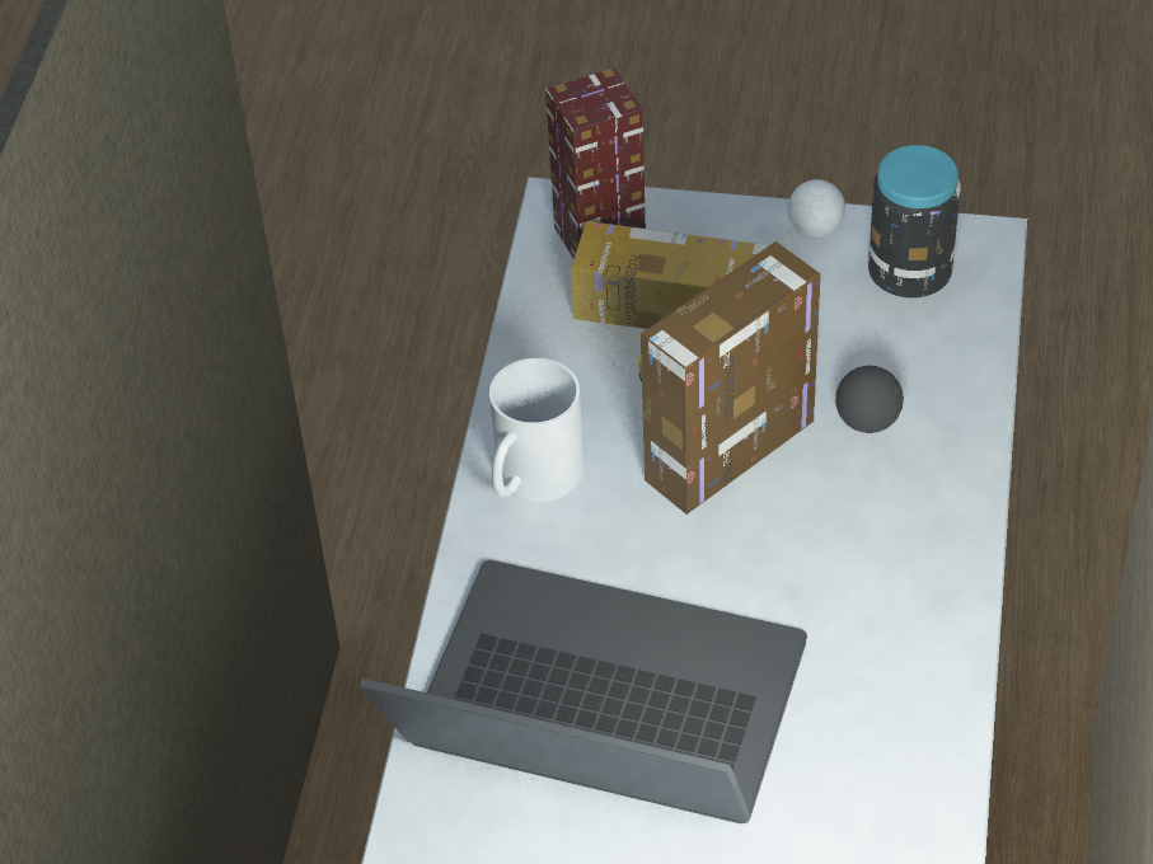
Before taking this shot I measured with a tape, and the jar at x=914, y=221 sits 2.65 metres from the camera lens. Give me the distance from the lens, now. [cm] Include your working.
Depth = 265.0 cm (from the question)
So the depth is 265.0 cm.
